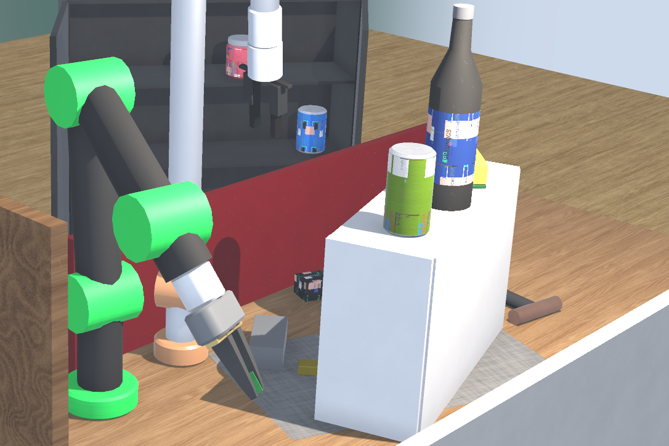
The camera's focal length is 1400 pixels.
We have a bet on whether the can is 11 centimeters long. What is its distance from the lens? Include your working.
Actual size ≈ 13.2 cm
Endpoints: (405, 236), (413, 142)
Size in pixels = √((413 - 405)² + (236 - 142)²) = 94 px
Distance = focal length × actual size / size in pixels = 1400 × 13.2 / 94 = 196.6 cm
